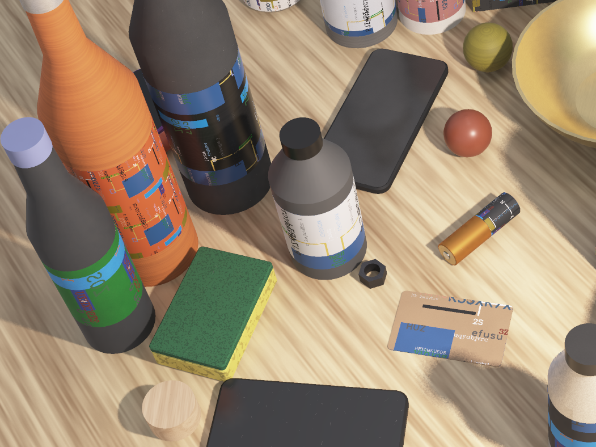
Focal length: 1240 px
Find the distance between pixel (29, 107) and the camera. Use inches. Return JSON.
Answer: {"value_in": 45.8}
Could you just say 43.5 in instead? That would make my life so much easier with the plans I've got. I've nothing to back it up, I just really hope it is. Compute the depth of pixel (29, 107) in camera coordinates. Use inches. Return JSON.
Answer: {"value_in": 45.8}
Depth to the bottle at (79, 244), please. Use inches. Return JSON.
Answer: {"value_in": 34.2}
